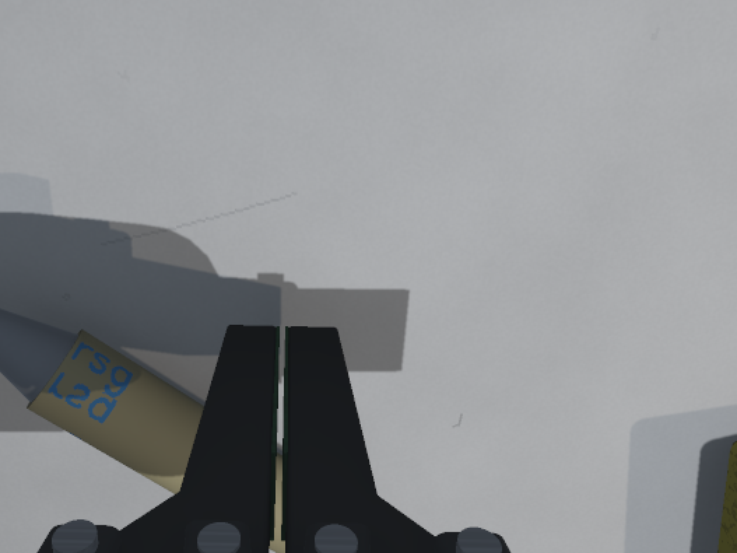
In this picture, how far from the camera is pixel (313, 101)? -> about 11.4 centimetres
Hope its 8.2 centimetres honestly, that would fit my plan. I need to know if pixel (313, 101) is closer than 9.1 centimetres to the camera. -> no
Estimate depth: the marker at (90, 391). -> about 11.2 centimetres
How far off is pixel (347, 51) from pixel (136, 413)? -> about 7.7 centimetres
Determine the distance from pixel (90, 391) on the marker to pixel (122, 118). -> about 5 centimetres
